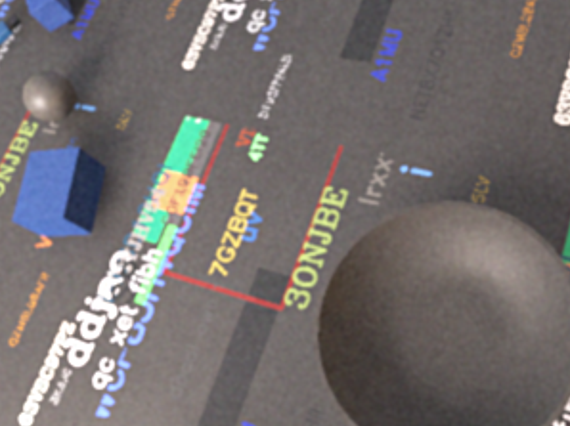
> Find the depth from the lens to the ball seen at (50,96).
510 mm, roughly.
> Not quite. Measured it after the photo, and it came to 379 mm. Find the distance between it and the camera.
Depth: 379 mm.
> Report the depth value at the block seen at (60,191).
That's 347 mm.
